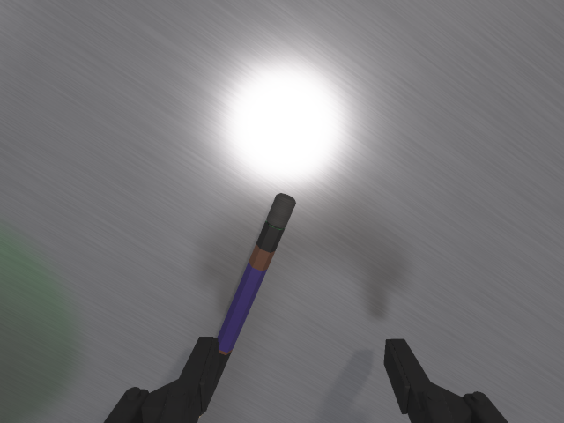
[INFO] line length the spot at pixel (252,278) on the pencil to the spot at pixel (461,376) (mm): 114
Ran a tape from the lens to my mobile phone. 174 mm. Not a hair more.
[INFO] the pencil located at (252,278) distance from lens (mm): 169
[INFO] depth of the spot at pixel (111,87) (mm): 154
